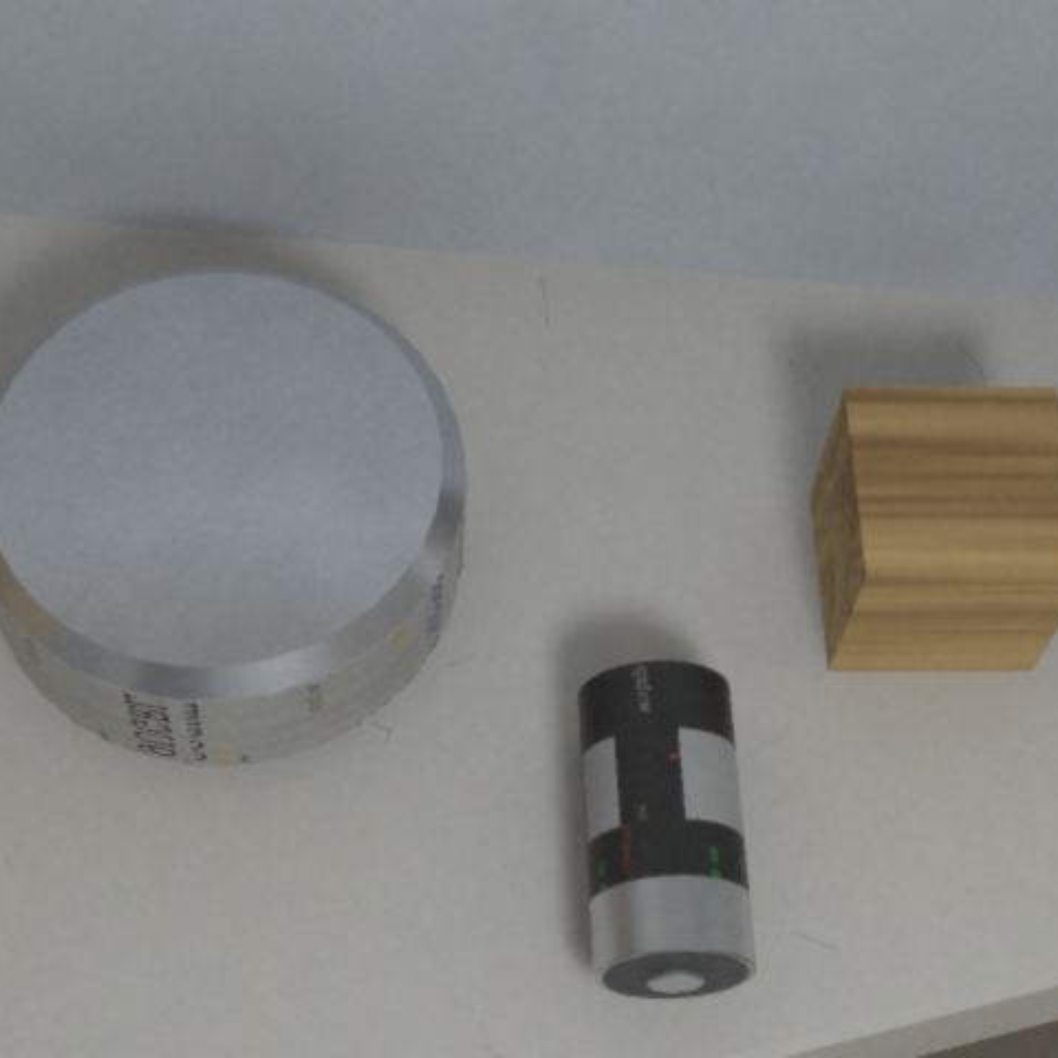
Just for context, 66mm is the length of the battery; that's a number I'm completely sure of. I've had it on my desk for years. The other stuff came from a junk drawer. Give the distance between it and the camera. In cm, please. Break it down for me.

Real span = 6.6 cm (from the question)
Edge pixels: (656, 661), (676, 997)
Apparent span = sqrt((676 - 656)^2 + (997 - 661)^2) = 337 px
Focal length ≈ 2200 px
Depth = focal length * real span / apparent span = 2200 * 6.6 / 337 = 43.1 cm
